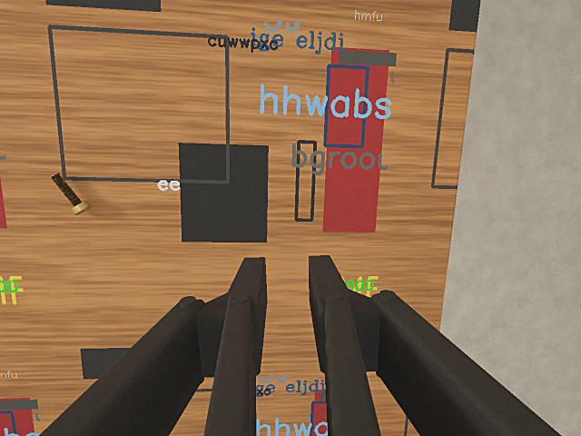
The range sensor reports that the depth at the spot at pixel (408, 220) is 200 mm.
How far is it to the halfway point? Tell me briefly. Going by the figure you gave, it's 100 mm.
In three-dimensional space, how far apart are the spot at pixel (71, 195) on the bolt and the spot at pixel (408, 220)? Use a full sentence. The segment joining the spot at pixel (71, 195) on the bolt and the spot at pixel (408, 220) has a length of 190 mm.
